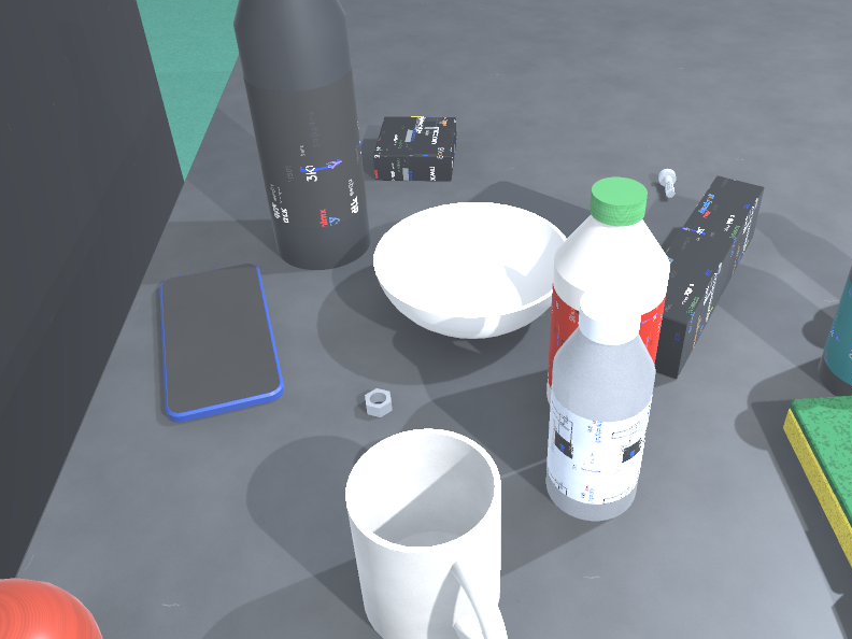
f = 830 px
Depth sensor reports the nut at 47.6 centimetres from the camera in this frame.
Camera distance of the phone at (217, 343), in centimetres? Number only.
50.8

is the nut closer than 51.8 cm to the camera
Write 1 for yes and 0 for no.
1

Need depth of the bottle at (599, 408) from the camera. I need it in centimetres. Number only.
36.4

